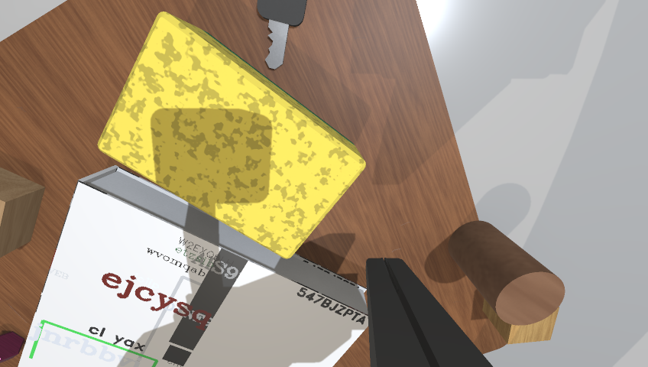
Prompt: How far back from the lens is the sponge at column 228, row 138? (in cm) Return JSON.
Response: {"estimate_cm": 10}

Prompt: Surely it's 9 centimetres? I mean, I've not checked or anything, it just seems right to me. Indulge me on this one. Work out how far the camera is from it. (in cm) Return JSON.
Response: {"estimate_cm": 10}

